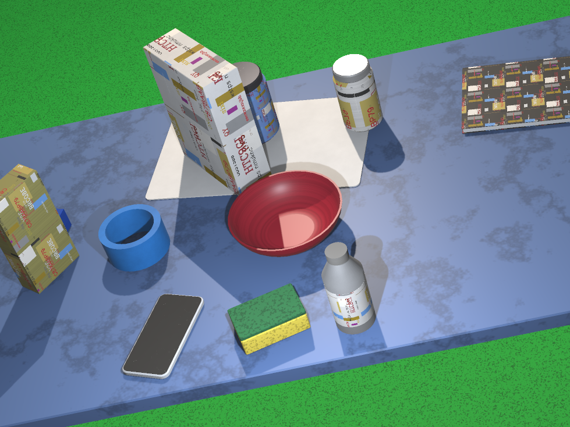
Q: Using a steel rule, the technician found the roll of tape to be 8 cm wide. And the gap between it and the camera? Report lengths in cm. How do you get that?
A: Actual size ≈ 8.0 cm (as stated)
Edge pixels: (105, 251), (163, 223)
Size in pixels = √((163 - 105)² + (251 - 223)²) = 64 px
Focal length ≈ 1180 px
Depth = focal length · actual size / size in pixels = 1180 · 8.0 / 64 = 147.5 cm
